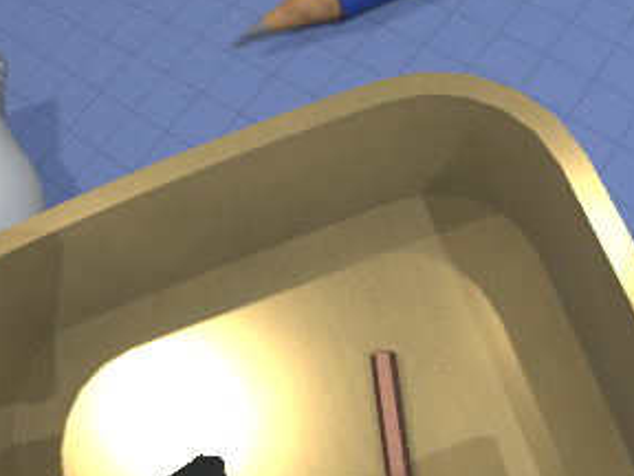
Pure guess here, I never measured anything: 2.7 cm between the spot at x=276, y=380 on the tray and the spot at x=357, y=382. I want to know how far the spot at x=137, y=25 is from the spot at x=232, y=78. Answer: 4.9 cm.
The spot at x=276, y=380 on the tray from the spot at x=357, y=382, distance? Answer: 2.1 cm.
